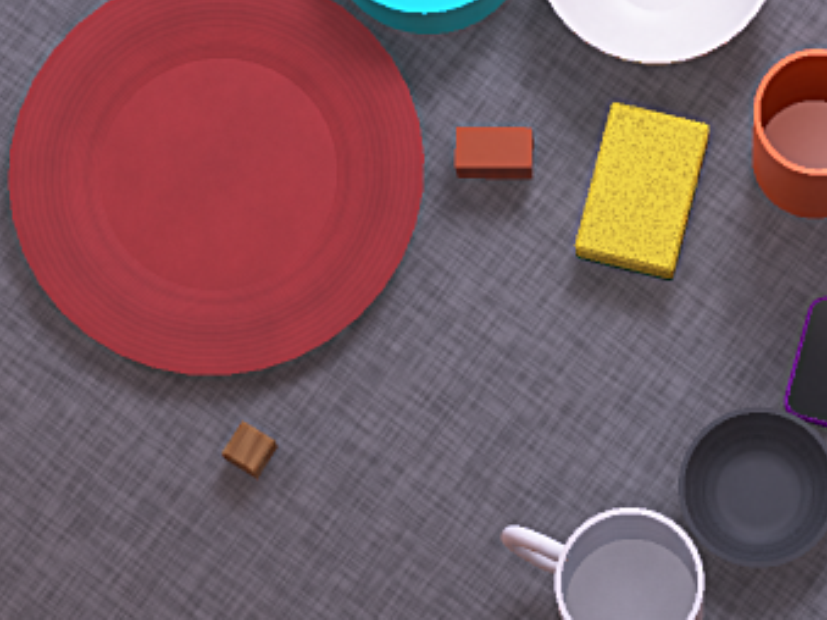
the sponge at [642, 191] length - 0.09 m
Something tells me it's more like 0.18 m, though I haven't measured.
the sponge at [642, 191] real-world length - 0.09 m
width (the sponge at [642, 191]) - 0.05 m
